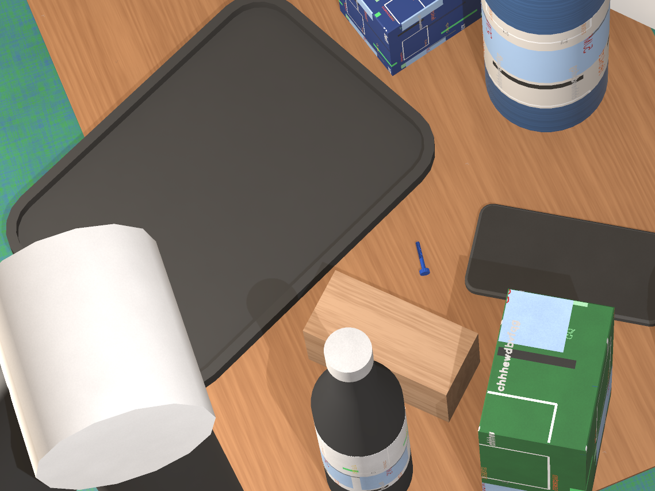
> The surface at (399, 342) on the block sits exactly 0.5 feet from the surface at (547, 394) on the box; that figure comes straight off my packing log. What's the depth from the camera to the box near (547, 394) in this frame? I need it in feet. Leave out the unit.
6
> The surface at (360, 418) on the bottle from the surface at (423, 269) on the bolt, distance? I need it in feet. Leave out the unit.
0.7
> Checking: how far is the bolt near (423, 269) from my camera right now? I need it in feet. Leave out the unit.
6.7
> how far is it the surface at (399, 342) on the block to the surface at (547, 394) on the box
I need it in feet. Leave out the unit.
0.5
